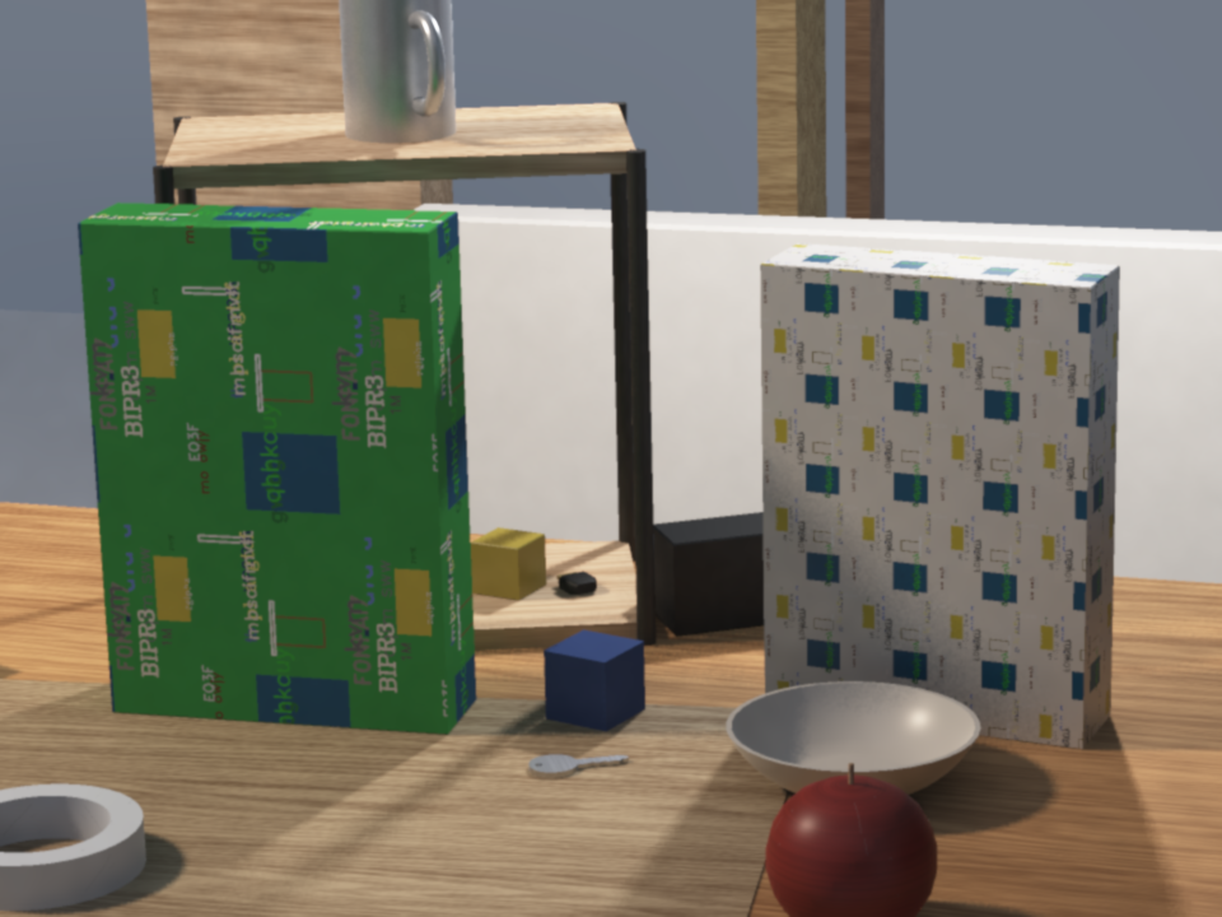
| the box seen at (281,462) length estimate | 0.3 meters |
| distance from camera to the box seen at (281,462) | 1.77 meters |
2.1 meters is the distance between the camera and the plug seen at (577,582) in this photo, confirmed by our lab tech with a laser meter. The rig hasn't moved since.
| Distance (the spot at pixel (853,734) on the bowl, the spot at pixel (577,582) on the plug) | 0.31 meters |
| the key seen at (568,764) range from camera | 1.83 meters |
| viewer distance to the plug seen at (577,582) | 2.1 meters |
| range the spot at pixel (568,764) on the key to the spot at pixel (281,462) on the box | 0.25 meters |
